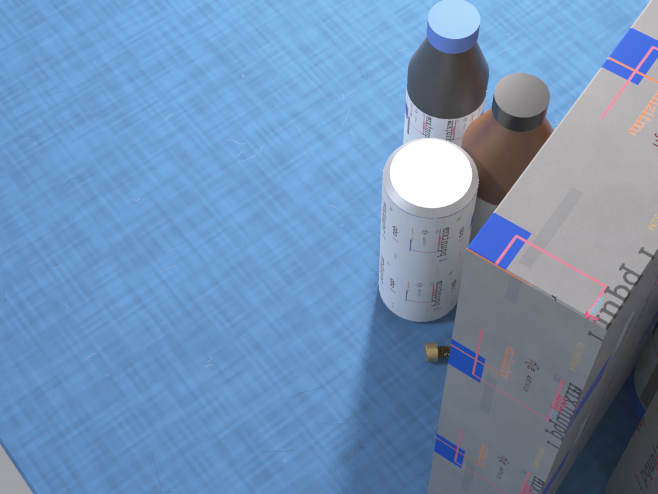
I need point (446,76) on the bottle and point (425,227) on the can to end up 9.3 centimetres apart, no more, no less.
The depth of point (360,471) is 72 centimetres.
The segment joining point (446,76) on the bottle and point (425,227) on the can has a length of 10.1 centimetres.
